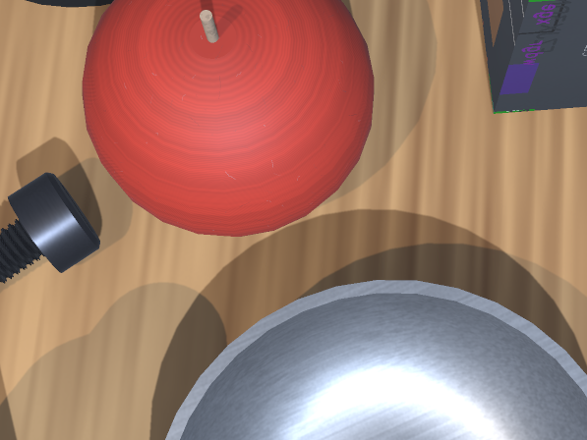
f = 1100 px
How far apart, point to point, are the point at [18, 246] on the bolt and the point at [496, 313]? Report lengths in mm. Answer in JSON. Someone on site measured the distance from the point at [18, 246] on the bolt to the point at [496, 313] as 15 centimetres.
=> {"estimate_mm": 150}
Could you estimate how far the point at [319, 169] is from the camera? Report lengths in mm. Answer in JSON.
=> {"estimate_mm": 312}
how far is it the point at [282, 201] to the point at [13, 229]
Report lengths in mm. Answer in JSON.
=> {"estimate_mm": 94}
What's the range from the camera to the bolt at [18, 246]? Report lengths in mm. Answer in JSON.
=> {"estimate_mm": 350}
